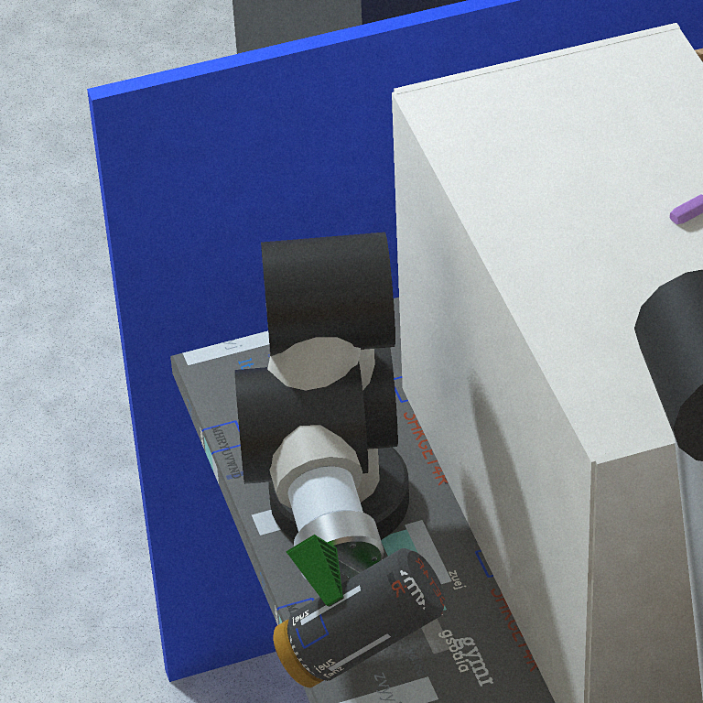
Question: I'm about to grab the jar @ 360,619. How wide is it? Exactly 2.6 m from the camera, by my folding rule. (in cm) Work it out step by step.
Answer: Distance ≈ 260.0 cm (your figure)
Edge pixels: (342, 590), (378, 652)
Apparent size = √((378 − 342)² + (652 − 590)²) = 72 px
Focal length ≈ 2790 px
Real size = distance × apparent size ÷ focal length = 260.0 × 72 ÷ 2790 = 6.7 cm
